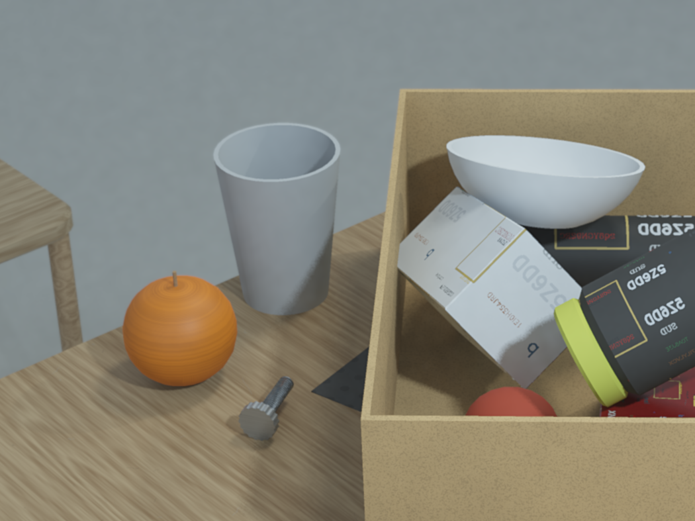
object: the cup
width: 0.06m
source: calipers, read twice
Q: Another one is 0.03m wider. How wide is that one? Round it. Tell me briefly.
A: That would be 0.09m.
